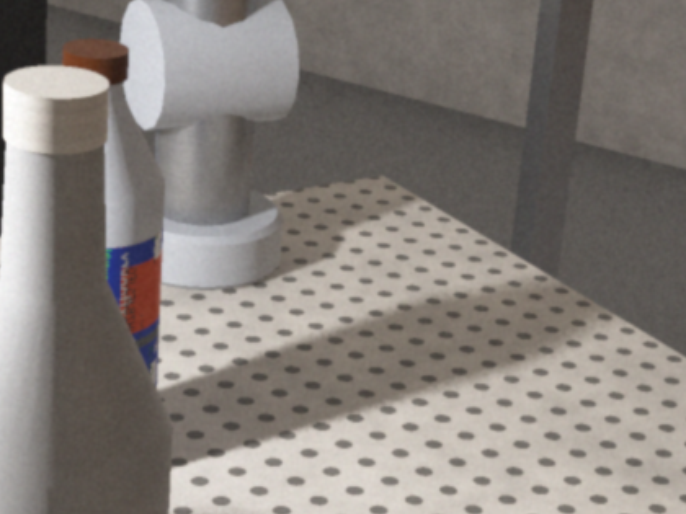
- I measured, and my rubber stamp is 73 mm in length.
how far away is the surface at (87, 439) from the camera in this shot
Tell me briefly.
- About 583 mm.
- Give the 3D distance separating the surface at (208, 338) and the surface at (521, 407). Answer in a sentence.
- They're about 187 mm apart.
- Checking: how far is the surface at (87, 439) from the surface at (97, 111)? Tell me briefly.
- 99 mm or so.
